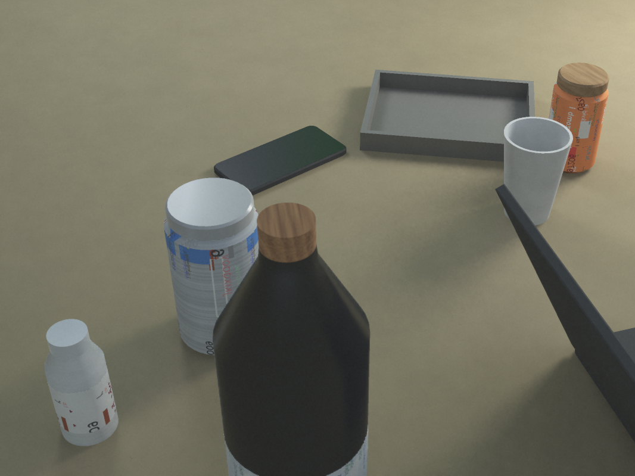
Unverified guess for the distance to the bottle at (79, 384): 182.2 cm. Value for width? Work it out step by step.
Distance from the camera ~ 71.8 cm
Endpoints: (49, 389), (108, 374)
Apparent size = sqrt((108 - 49)**2 + (389 - 374)**2) = 61 px
Focal length ~ 930 px
True size = distance from the camera * apparent size / focal length = 71.8 * 61 / 930 = 4.7 cm
